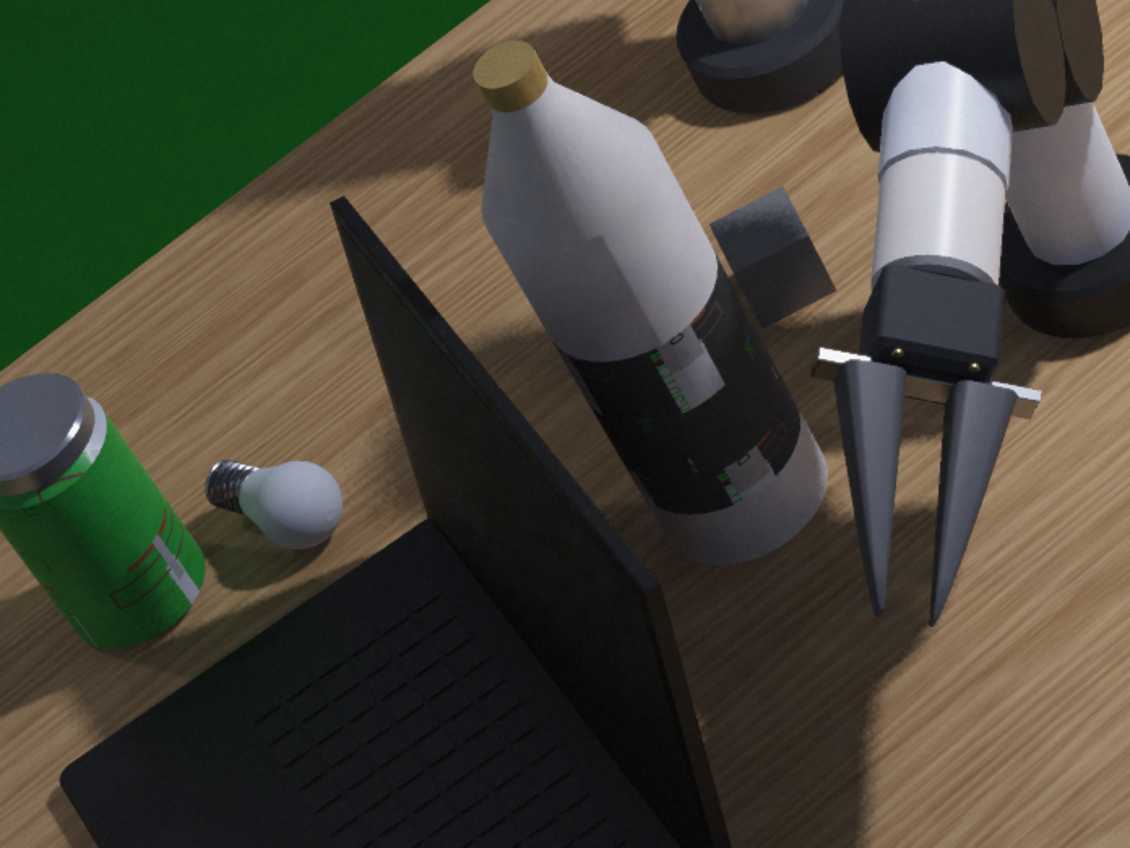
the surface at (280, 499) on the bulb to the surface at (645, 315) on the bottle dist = 0.3 metres
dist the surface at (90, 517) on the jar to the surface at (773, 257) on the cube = 0.36 metres
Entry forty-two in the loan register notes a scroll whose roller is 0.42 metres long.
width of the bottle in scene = 0.09 metres
